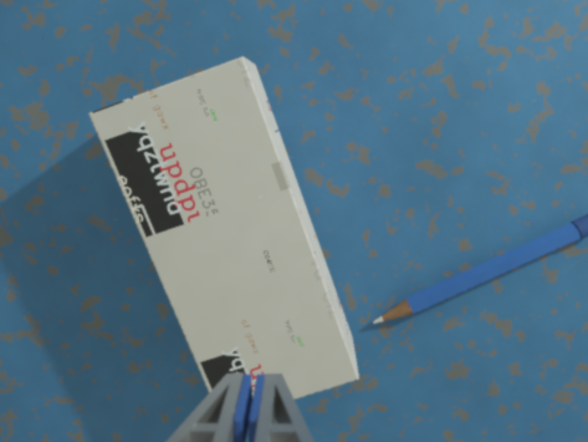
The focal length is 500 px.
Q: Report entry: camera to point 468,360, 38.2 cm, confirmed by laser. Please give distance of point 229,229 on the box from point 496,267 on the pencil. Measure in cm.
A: 19.1 cm.
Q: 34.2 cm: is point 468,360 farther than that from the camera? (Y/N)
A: Y.
